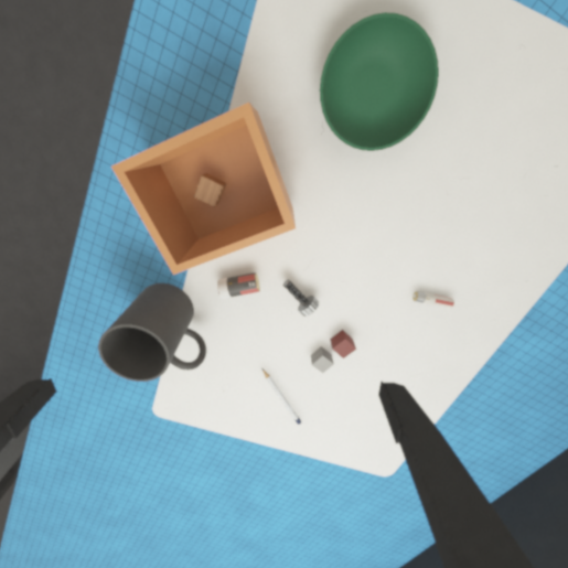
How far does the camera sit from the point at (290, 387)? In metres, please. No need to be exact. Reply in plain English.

Measured from the camera, the point at (290, 387) is 0.49 m away.

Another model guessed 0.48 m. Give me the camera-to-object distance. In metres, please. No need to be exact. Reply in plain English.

The point at (290, 387) has a depth from the camera of 0.49 m.

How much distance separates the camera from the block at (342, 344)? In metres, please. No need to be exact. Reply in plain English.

The camera sees the block at (342, 344) at a depth of 0.42 m.

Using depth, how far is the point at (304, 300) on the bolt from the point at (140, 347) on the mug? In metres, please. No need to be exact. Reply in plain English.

Measured point to point, the point at (304, 300) on the bolt and the point at (140, 347) on the mug are 0.22 m apart.

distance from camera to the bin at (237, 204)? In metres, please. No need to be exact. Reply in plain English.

The bin at (237, 204) sits 0.36 m from the camera.

